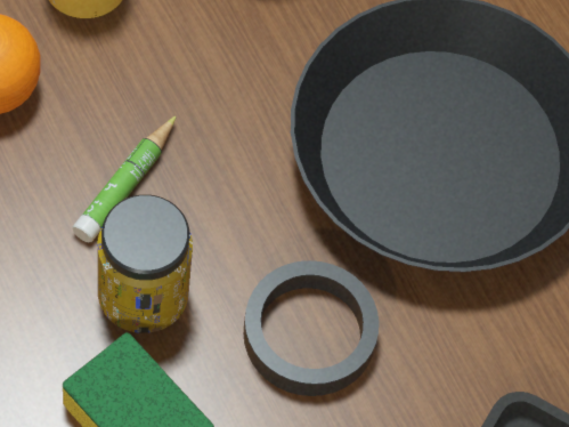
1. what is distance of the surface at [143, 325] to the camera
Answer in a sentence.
The surface at [143, 325] sits about 171 centimetres away.
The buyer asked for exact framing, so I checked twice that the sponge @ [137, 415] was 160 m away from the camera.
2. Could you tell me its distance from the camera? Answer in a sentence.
Roughly 165 centimetres. The 160 m figure must have the wrong number or unit.
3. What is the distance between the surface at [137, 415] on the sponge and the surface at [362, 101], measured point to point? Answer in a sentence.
The distance is about 33 centimetres.
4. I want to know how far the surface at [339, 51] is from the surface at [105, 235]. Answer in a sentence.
My estimate is 28 centimetres.
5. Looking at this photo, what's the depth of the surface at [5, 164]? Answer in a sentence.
The depth is 178 centimetres.
